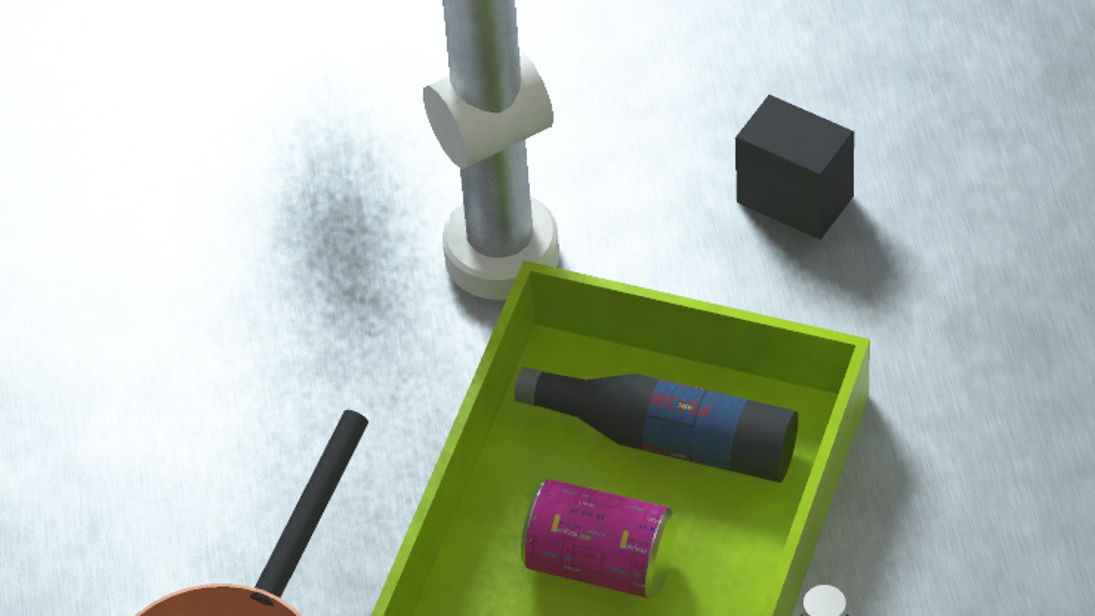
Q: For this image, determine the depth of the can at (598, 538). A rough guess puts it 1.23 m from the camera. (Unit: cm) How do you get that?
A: Real span ~ 7.1 cm
Endpoints: (588, 582), (609, 494)
Span in pixels = sqrt((609 - 588)**2 + (582 - 494)**2) = 90 px
Focal length ~ 4050 px
Distance = focal length * real span / span in pixels = 4050 * 7.1 / 90 = 319.5 cm
